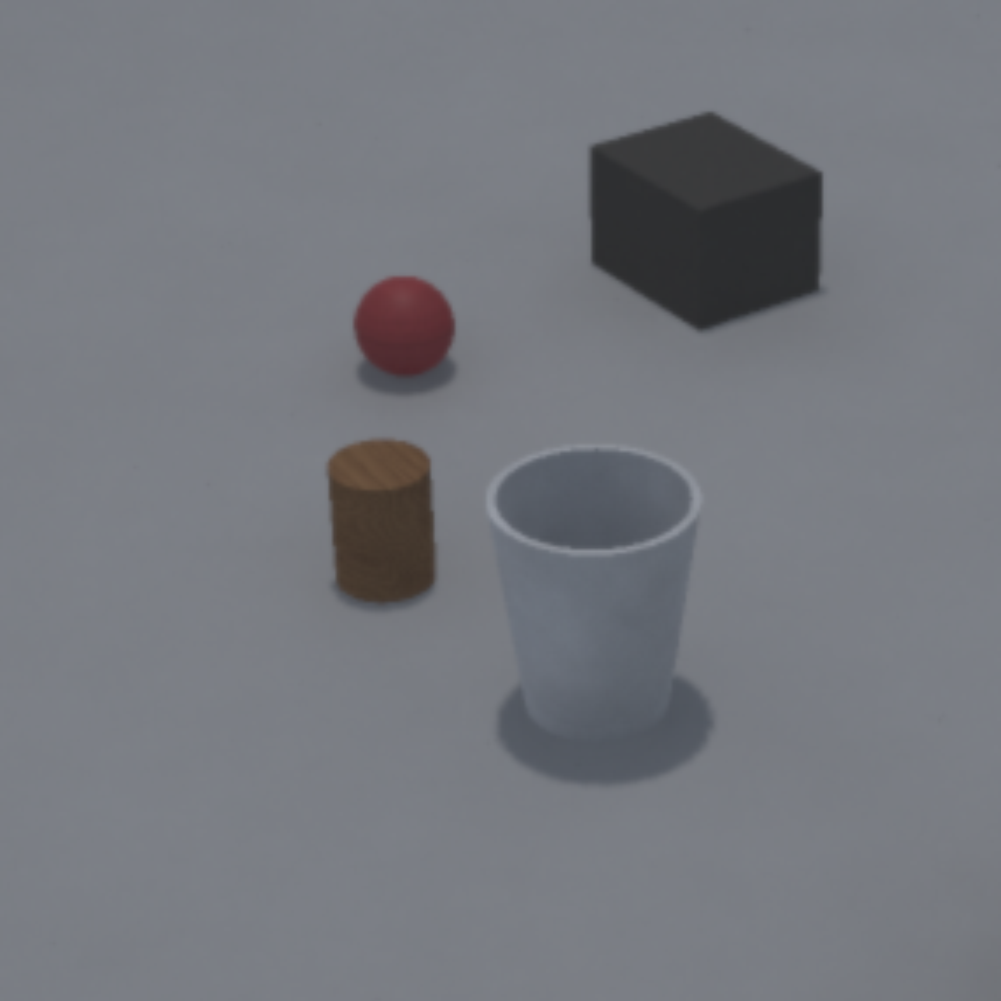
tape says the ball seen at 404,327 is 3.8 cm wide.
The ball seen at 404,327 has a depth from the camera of 111.6 cm.
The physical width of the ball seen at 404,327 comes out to 3.8 cm.
